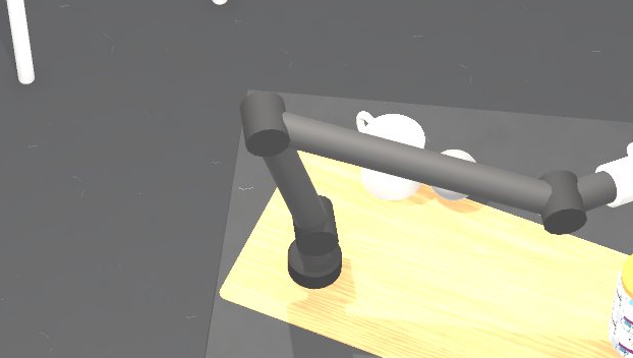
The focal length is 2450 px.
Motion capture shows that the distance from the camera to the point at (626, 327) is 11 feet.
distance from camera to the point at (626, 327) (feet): 11
